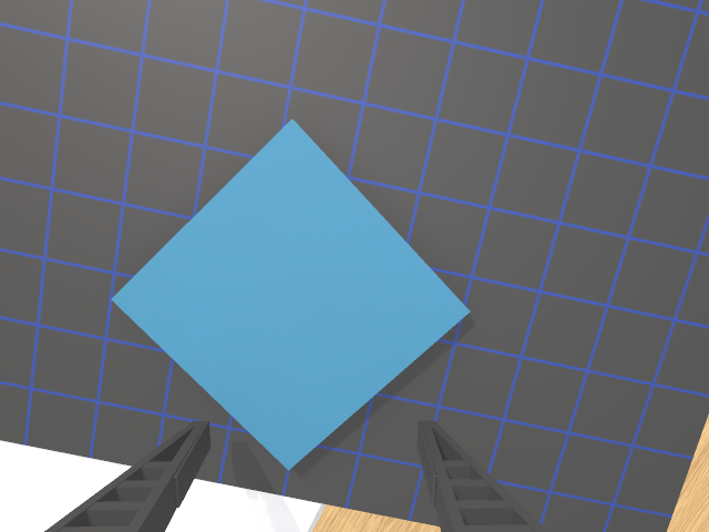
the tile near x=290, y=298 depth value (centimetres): 12.5
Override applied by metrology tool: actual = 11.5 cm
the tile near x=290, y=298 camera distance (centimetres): 11.5
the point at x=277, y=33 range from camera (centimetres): 11
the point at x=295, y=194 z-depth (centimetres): 11.1
